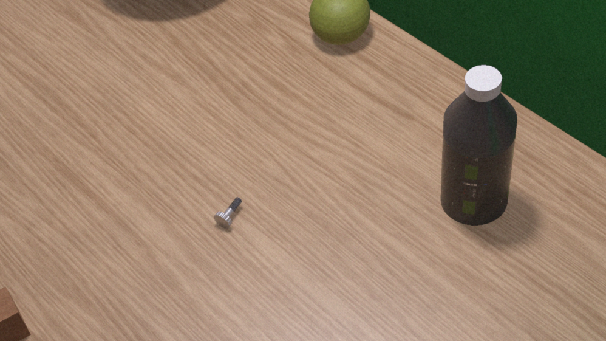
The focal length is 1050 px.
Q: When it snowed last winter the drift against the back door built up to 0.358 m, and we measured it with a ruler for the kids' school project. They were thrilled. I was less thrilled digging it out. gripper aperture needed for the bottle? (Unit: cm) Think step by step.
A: Depth ≈ 92.9 cm
Opposite edges: (442, 143), (513, 147)
Apparent size = √((513 - 442)² + (147 - 143)²) = 71 px
Actual size = depth × apparent size / focal length = 92.9 × 71 / 1050 = 6.3 cm
